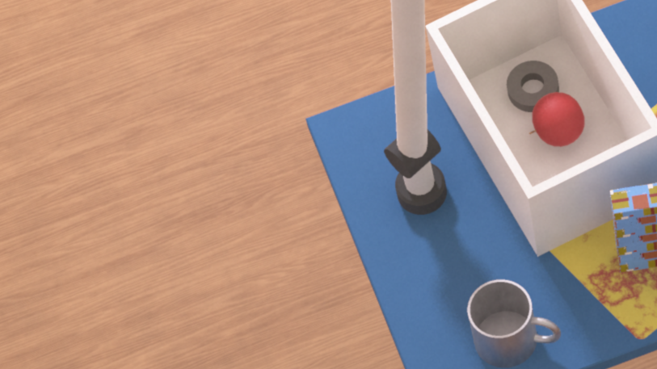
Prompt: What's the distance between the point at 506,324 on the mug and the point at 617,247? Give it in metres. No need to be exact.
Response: From the point at 506,324 on the mug to the point at 617,247 it is 0.2 m.

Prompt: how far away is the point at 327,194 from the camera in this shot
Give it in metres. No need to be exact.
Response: The depth of the point at 327,194 is 5.2 m.

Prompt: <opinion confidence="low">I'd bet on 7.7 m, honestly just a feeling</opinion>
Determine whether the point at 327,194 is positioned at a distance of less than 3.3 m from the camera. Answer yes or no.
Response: No.

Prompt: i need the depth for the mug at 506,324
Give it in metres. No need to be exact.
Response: The range from the camera to the mug at 506,324 is 4.1 m.

